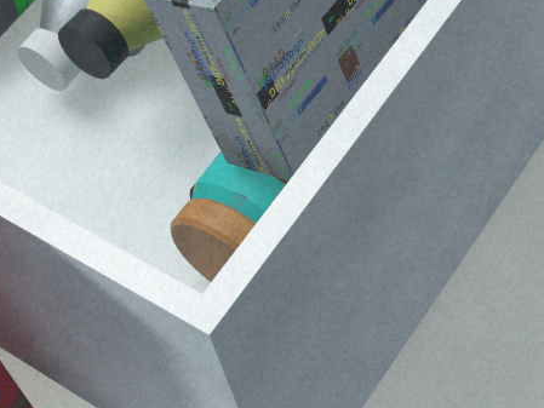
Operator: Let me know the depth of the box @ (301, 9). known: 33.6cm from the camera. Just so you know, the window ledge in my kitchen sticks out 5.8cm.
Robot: 33.6cm.
